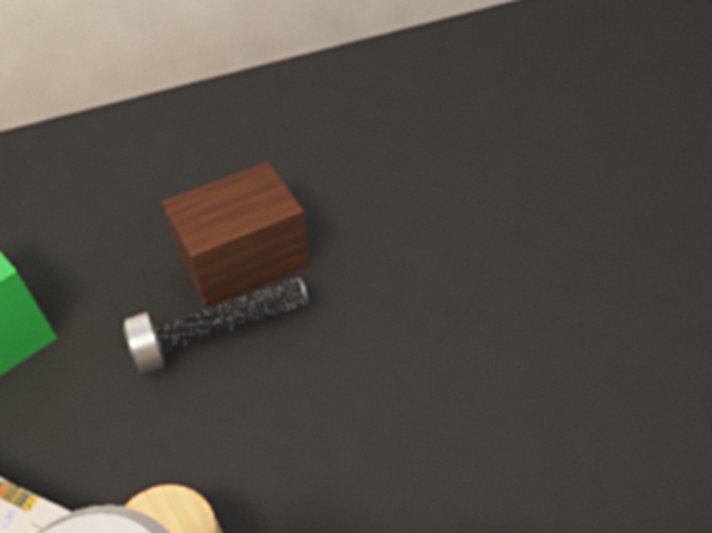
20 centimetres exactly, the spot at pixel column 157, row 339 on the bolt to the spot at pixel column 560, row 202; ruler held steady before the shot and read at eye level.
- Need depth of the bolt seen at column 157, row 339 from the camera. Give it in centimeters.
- Roughly 28.8 centimetres
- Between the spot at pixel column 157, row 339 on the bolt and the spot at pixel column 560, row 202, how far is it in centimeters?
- 20 centimetres
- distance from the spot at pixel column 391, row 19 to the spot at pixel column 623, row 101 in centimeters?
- Roughly 25.4 centimetres
